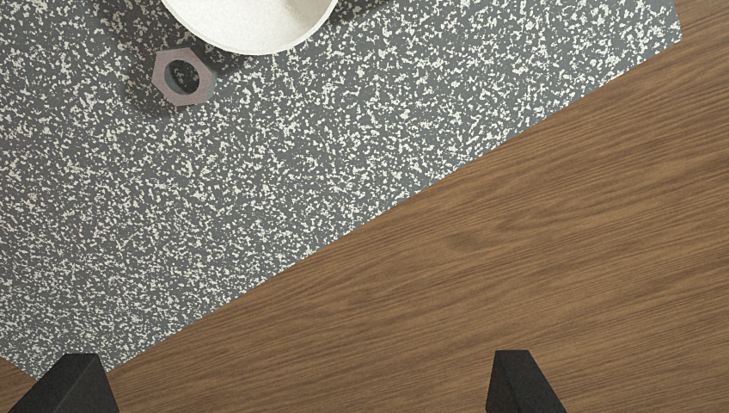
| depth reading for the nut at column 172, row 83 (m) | 0.311 |
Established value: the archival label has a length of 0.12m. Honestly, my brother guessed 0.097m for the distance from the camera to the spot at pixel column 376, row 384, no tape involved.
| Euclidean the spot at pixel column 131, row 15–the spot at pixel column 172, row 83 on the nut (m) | 0.053 |
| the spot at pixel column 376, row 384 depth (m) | 0.488 |
